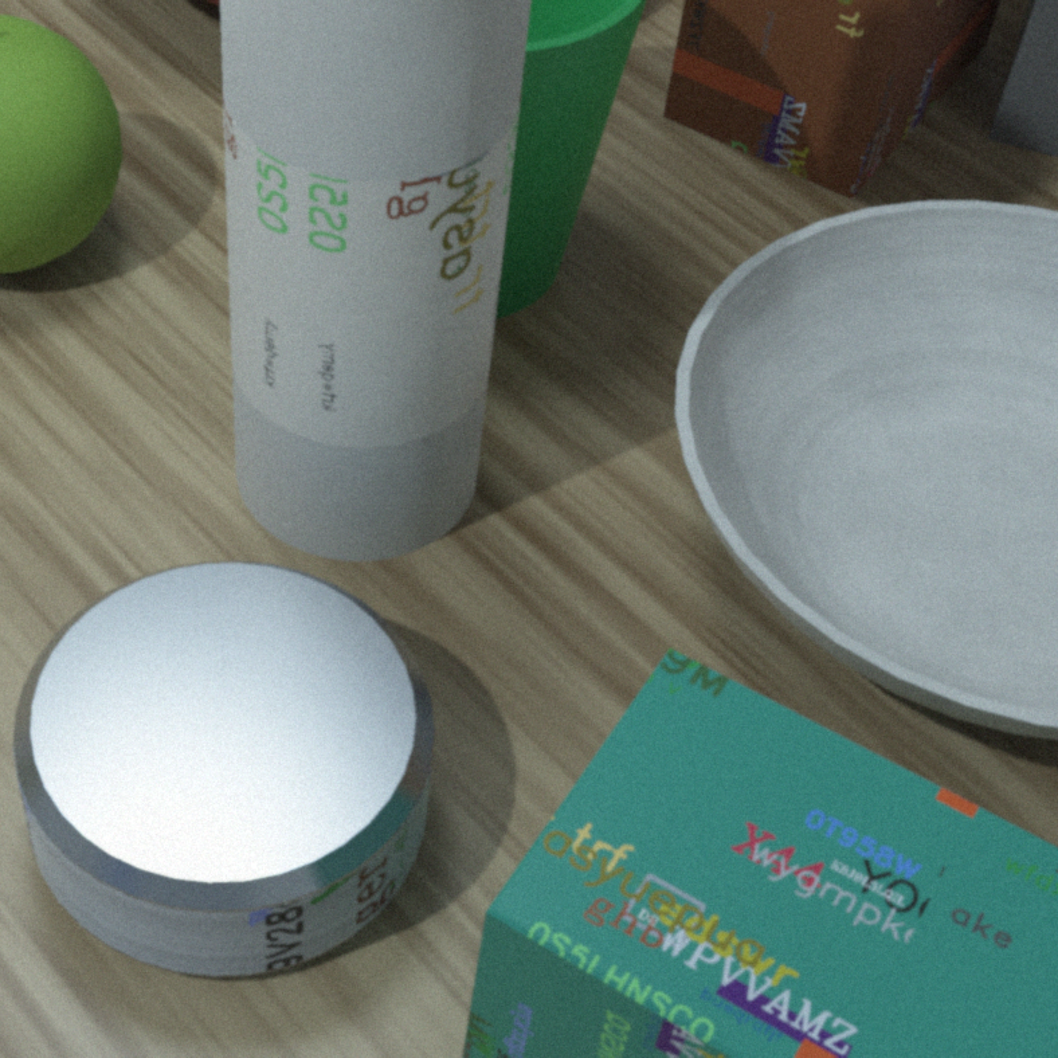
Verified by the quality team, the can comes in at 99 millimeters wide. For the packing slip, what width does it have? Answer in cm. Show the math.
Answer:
Physical size ≈ 9.9 cm (given)
Answer: 9.9 cm
